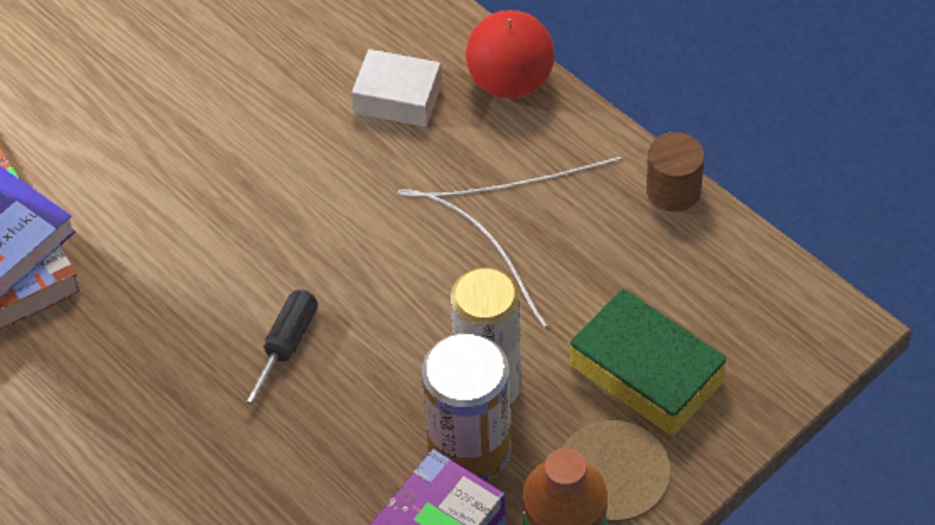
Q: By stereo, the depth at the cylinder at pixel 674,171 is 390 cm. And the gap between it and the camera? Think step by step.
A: Distance from the camera ~ 390.0 cm (given)
So the depth is 390.0 cm.
